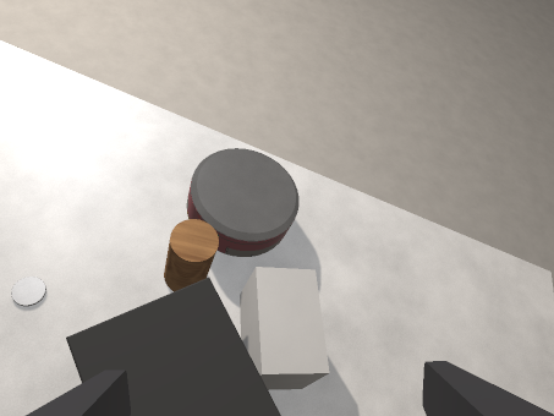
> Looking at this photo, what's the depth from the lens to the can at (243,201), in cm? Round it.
~32 cm
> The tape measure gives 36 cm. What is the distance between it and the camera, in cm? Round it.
36 cm
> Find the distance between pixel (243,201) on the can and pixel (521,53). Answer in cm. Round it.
~277 cm
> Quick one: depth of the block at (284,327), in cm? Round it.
~29 cm
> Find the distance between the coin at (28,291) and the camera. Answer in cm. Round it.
~31 cm
